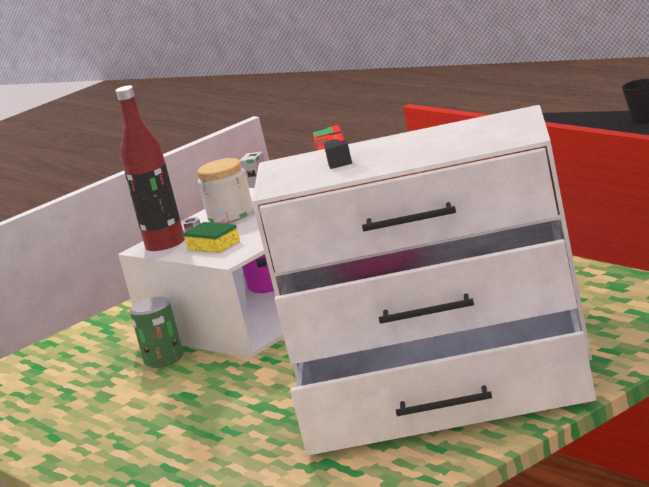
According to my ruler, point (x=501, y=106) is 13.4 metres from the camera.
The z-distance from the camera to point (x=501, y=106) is 13.4 metres.
